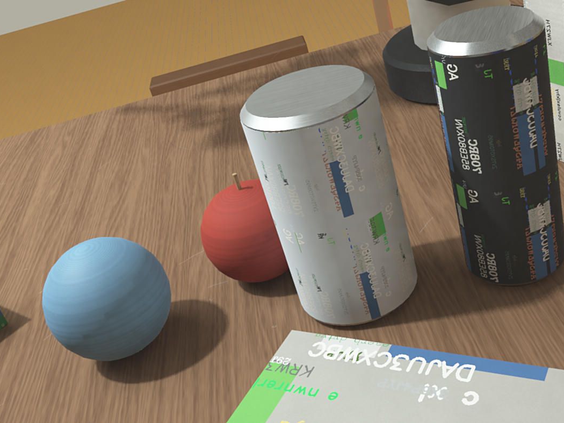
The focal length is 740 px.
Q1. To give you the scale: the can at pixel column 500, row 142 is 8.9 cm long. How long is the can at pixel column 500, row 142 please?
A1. 8.9 cm

